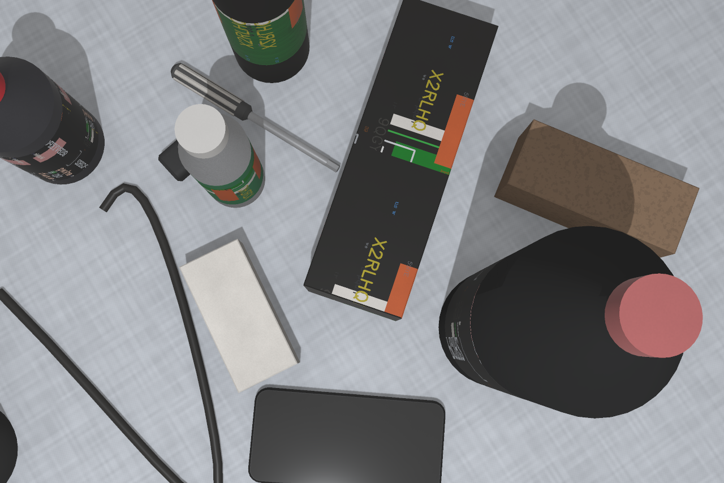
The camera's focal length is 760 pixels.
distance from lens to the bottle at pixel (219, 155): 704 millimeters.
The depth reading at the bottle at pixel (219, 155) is 704 millimeters.
